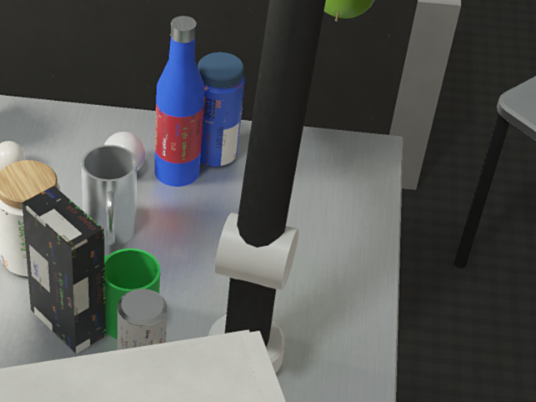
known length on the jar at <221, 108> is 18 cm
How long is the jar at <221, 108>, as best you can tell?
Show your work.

Physical span ≈ 18.0 cm (from the question)
Answer: 18.0 cm
